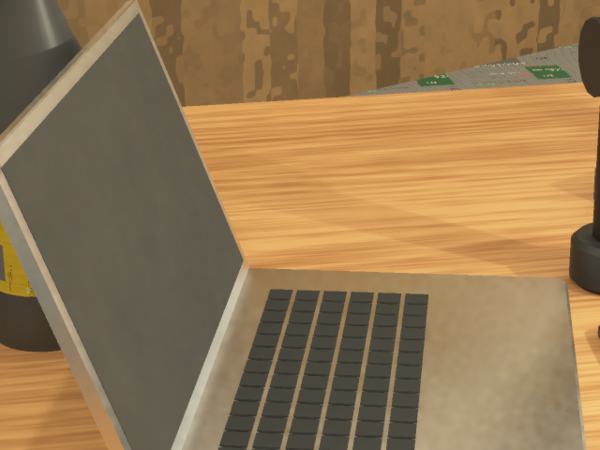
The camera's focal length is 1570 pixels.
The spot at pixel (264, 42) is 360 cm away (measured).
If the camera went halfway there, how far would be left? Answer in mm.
It works out to 1800 millimeters.
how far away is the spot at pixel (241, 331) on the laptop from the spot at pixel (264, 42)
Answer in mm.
It comes to 2600 millimeters.
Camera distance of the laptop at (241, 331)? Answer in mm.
Depth: 1047 millimeters.
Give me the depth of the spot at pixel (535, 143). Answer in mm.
It's 1450 millimeters away.
